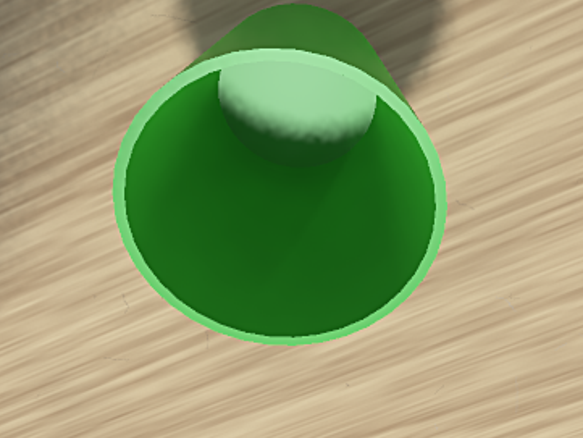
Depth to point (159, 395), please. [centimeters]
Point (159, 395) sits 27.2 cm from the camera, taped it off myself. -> That's given as 27.2 cm.
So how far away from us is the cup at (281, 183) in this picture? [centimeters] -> It's 22.1 cm away.
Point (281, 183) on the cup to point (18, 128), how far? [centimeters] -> I get 7.1 cm.
